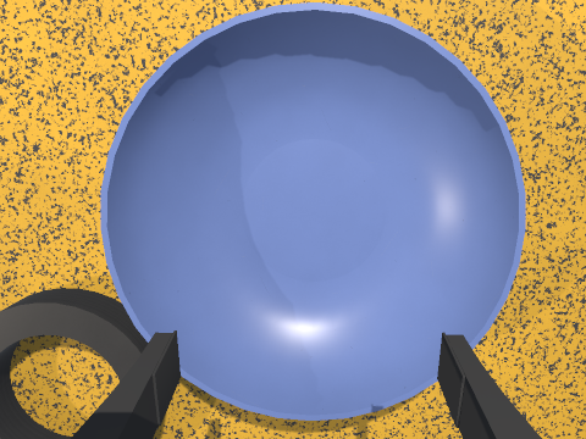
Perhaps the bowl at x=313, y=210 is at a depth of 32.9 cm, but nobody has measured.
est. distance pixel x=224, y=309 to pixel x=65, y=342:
10 cm.
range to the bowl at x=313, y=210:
26.4 cm.
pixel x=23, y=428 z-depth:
29 cm.
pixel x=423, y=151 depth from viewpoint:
24.9 cm.
